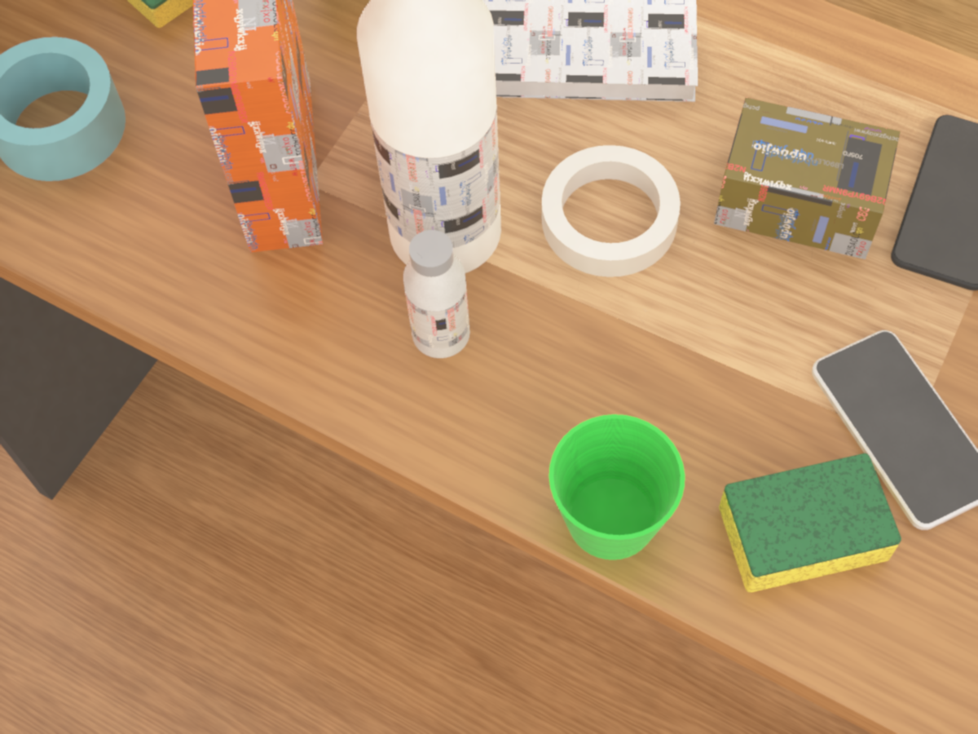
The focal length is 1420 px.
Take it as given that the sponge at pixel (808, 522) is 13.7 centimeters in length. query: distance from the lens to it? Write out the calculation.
True size ≈ 13.7 cm (as stated)
Opposite edges: (729, 540), (887, 503)
Apparent size = sqrt((887 - 729)^2 + (540 - 503)^2) = 162 px
Distance = focal length * true size / apparent size = 1420 * 13.7 / 162 = 120.1 cm
